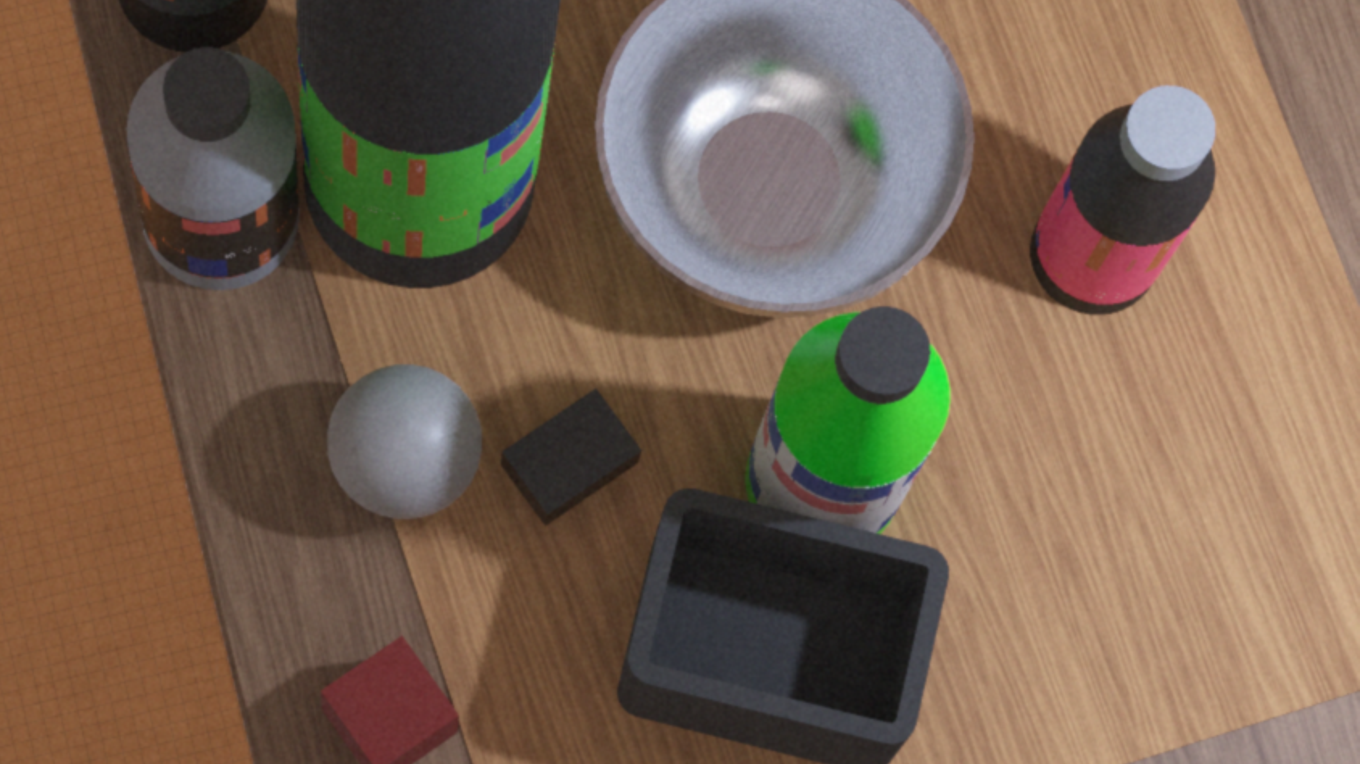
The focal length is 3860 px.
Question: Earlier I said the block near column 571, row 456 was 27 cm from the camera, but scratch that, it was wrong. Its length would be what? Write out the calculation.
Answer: Distance: about 141.7 cm
Edges: (520, 491), (620, 423)
Size in the image = sqrt((620 - 520)^2 + (491 - 423)^2) = 121 px
Real size = distance * size in the image / focal length = 141.7 * 121 / 3860 = 4.4 cm
